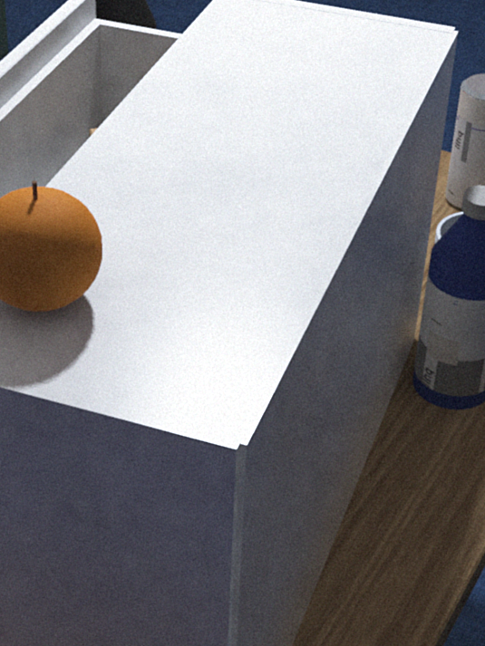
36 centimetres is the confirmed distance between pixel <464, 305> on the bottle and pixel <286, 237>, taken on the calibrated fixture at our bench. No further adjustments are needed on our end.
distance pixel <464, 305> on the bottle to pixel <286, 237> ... 36 centimetres.
